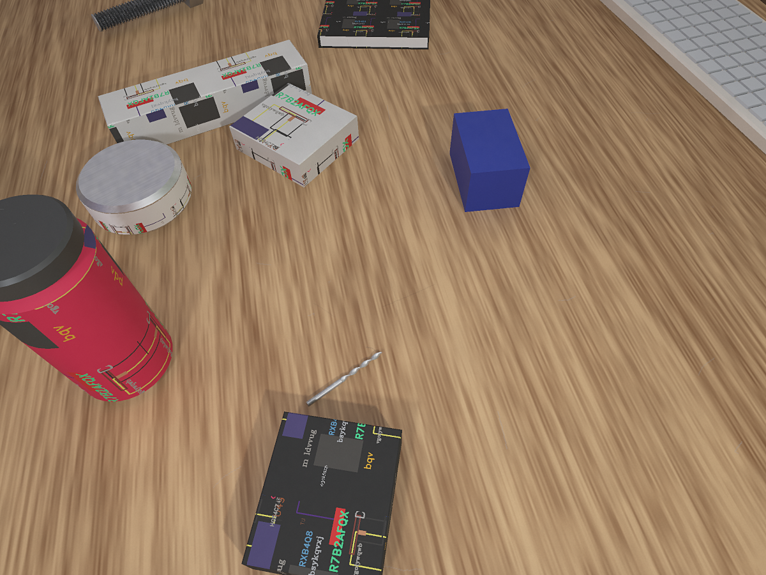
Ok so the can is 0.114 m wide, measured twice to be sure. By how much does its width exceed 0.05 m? 0.064 m
